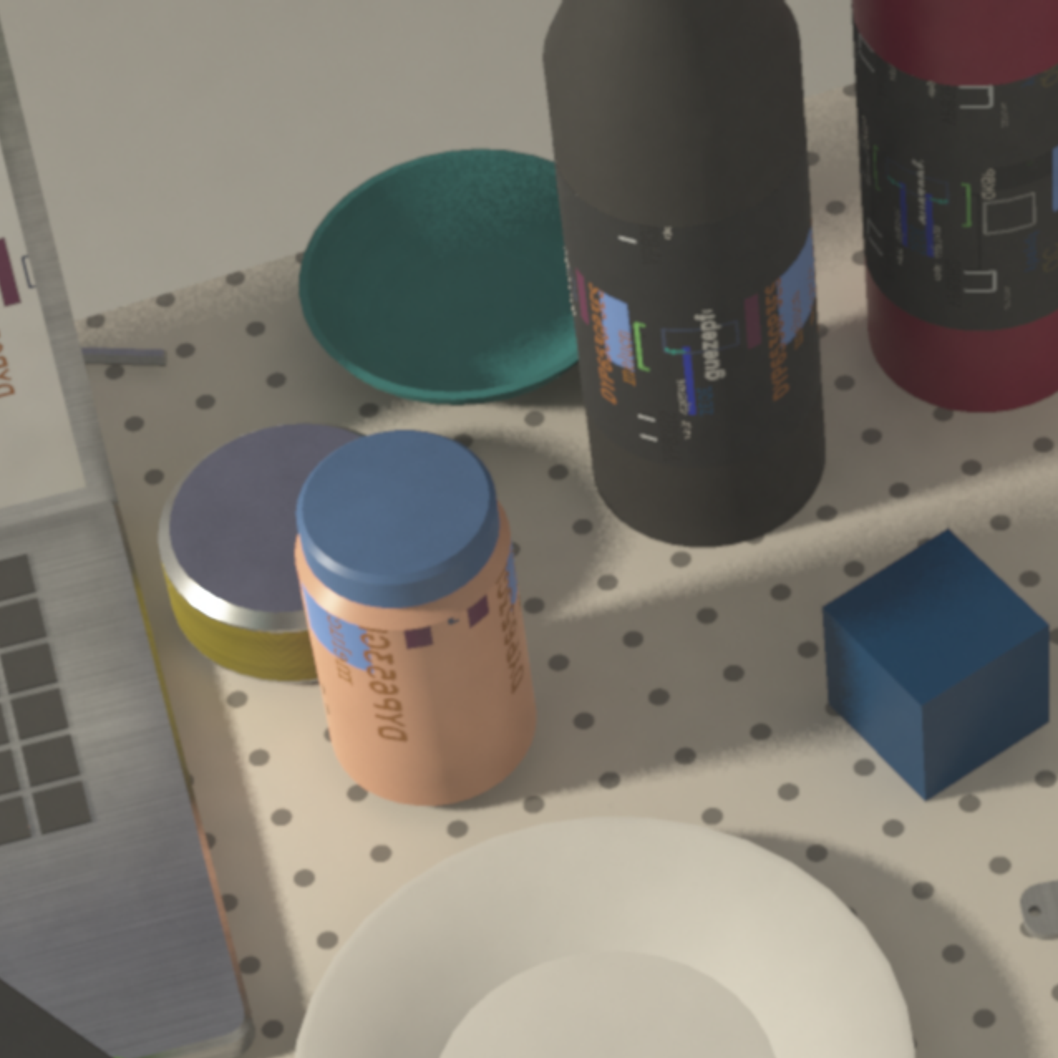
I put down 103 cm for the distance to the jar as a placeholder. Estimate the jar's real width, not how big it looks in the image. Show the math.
Distance from the camera ≈ 143.0 cm
Edges: (310, 633), (520, 601)
Span in the image = sqrt((520 - 310)^2 + (633 - 601)^2) = 212 px
Focal length ≈ 4810 px
True span = distance from the camera * span in the image / focal length = 143.0 * 212 / 4810 = 6.3 cm
